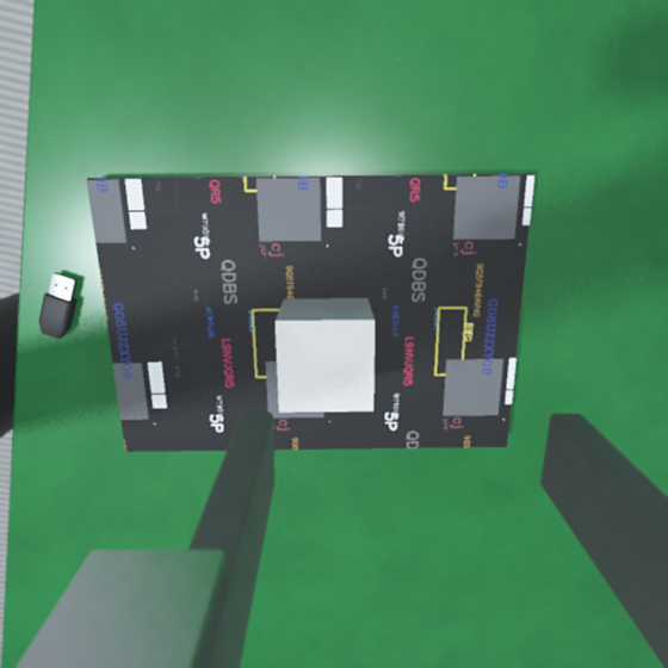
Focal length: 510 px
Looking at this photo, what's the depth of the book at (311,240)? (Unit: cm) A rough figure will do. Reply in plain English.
Roughly 26cm.
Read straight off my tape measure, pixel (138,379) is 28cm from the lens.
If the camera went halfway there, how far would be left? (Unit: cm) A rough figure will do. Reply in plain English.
It works out to 14cm.
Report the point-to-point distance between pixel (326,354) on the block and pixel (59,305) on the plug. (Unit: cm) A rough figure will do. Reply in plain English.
It comes to 15cm.
